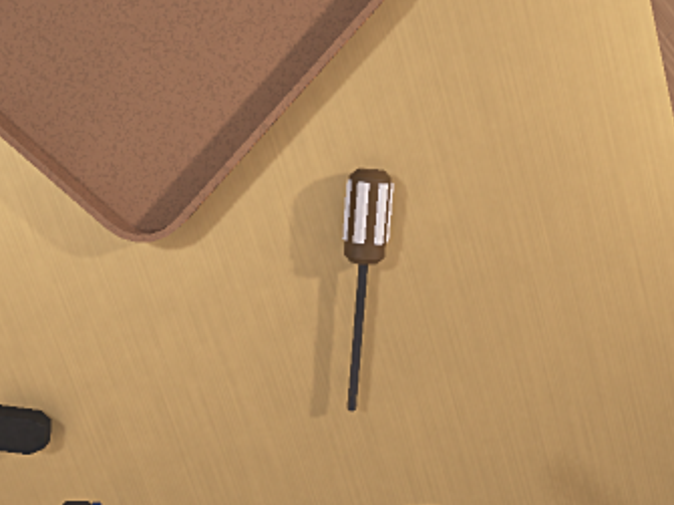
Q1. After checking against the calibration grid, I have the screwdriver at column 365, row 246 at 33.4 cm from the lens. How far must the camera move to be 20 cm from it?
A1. That comes to 13.4 cm.

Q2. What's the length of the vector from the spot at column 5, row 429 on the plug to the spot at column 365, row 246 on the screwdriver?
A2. It comes to 18.6 cm.

